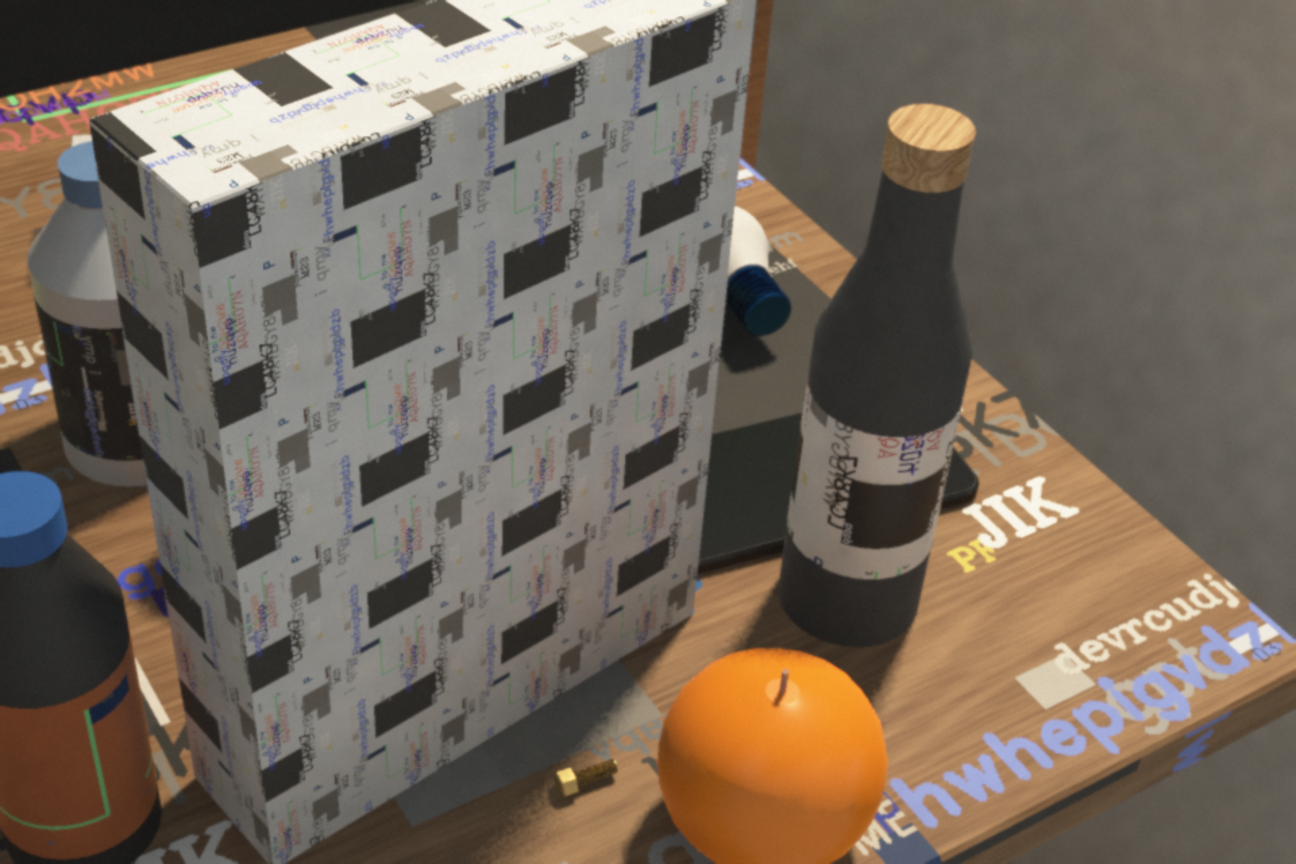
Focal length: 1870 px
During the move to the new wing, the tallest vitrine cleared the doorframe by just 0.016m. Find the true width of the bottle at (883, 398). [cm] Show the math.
Depth ~ 70.1 cm
Edges: (810, 359), (964, 391)
Span in the image = sqrt((964 - 810)**2 + (391 - 359)**2) = 157 px
Physical span = depth * span in the image / focal length = 70.1 * 157 / 1870 = 5.9 cm
